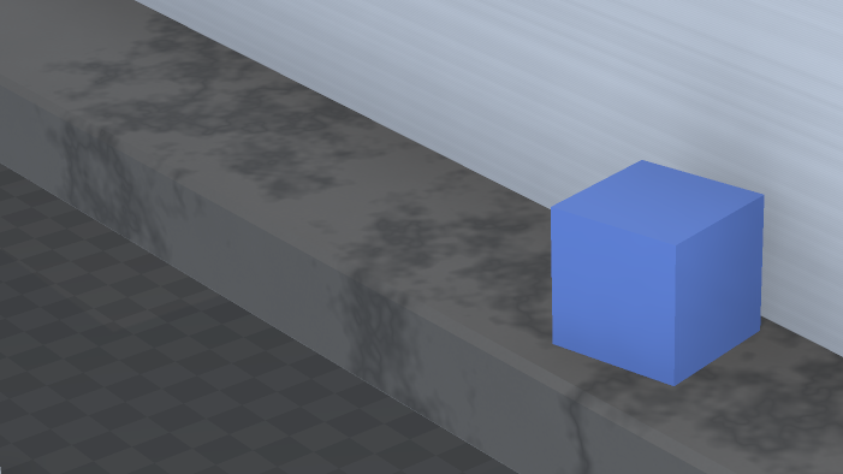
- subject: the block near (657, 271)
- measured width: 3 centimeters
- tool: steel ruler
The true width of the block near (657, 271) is 3 centimeters.
